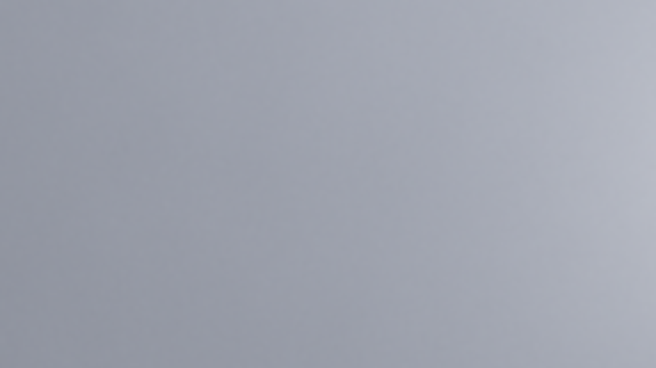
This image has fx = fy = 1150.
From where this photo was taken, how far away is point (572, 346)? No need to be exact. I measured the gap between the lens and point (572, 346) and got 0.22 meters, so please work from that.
0.22 meters
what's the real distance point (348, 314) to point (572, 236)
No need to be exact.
0.05 meters
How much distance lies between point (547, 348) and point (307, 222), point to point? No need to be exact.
0.05 meters
